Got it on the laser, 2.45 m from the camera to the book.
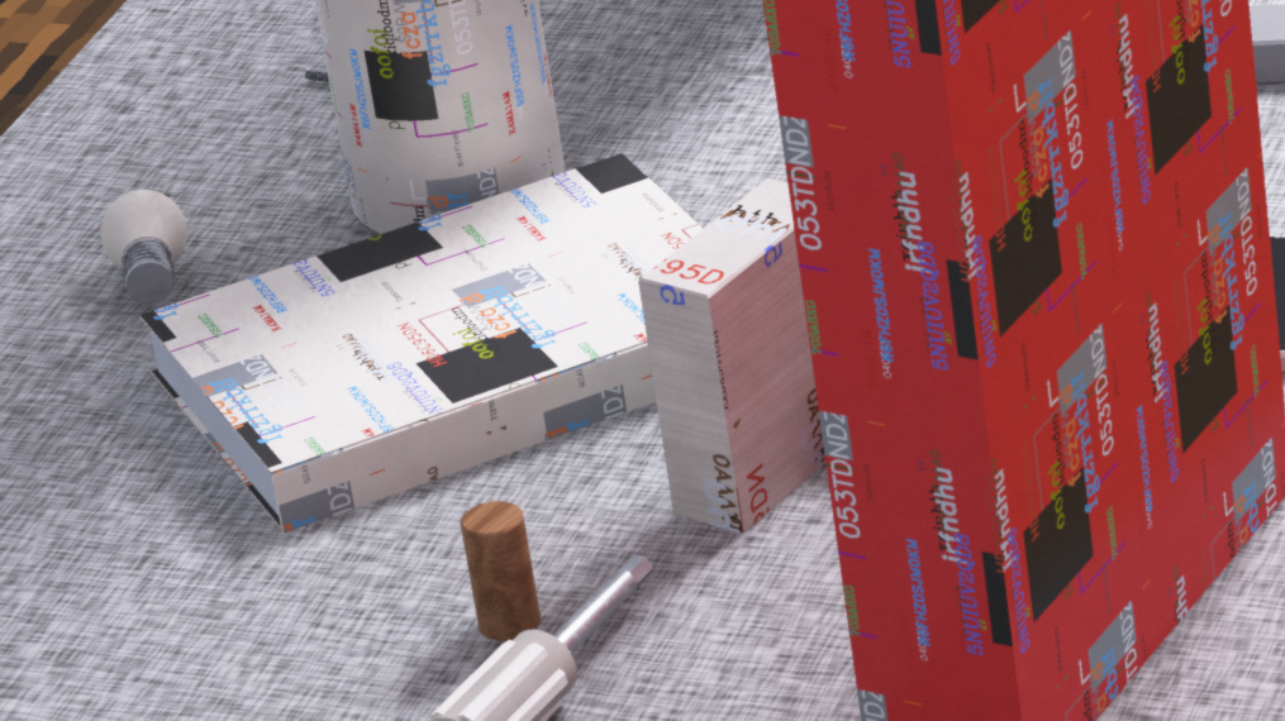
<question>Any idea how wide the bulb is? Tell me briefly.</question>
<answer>0.04 m</answer>
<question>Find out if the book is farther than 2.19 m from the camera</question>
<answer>Yep.</answer>
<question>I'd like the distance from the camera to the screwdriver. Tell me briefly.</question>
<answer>The depth is 2.23 m.</answer>
